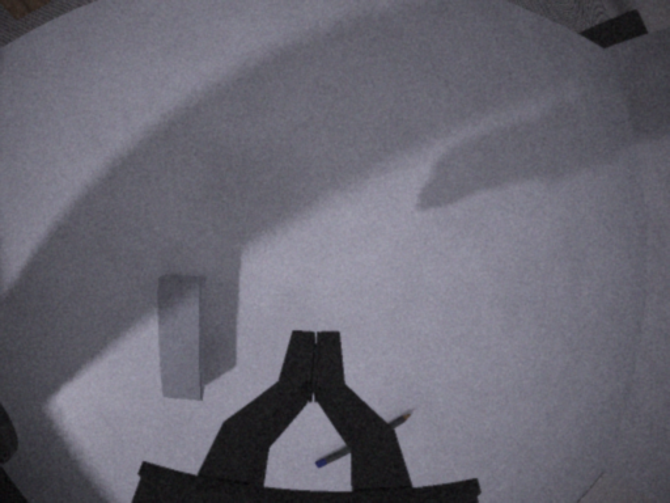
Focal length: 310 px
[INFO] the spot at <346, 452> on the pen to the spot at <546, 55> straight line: 53.5cm
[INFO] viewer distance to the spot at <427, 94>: 24cm
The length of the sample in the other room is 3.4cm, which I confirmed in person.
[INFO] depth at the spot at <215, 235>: 19.8cm
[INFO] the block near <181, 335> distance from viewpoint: 17.3cm
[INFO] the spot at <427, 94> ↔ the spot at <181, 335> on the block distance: 27cm
